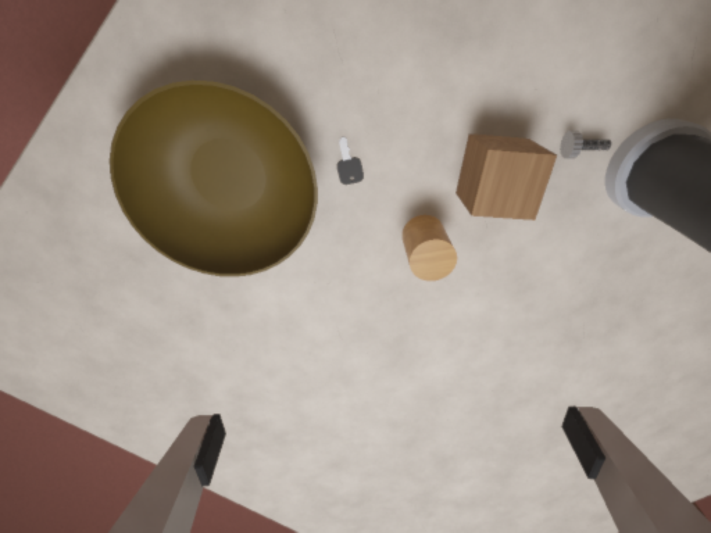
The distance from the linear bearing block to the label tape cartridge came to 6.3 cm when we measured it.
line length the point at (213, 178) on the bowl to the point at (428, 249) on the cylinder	21.2 cm.
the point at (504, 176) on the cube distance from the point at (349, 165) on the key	13.8 cm.
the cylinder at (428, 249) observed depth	36.1 cm.
